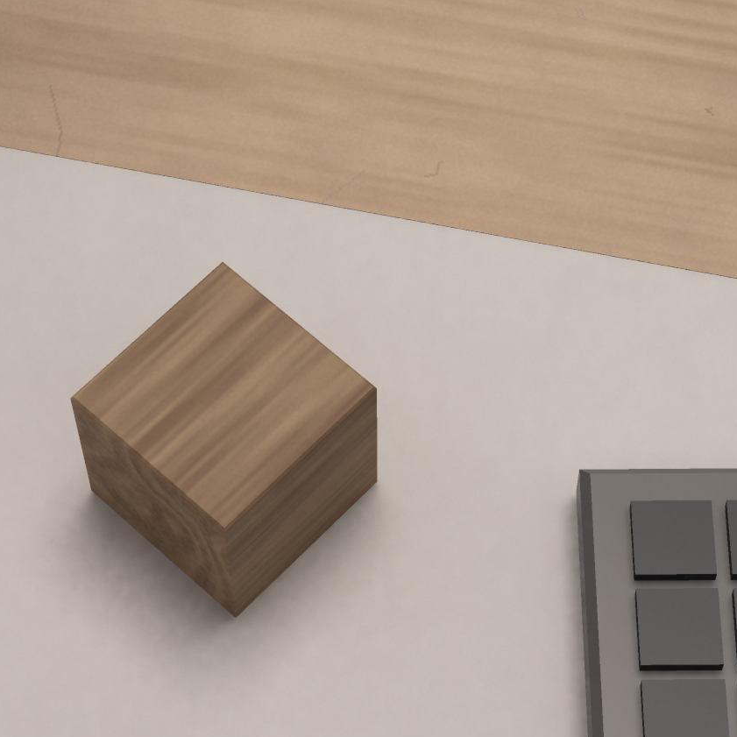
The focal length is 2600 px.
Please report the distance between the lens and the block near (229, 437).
0.496 m
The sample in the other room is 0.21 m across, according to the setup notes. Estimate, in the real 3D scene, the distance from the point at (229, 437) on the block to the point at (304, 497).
0.023 m
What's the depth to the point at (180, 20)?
0.594 m
